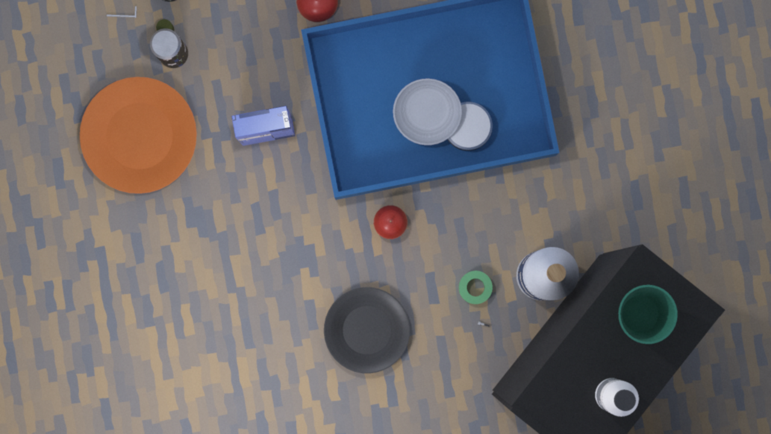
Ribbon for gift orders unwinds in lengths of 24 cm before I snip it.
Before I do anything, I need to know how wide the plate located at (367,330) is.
about 15 cm
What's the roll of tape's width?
about 6 cm
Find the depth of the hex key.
about 340 cm
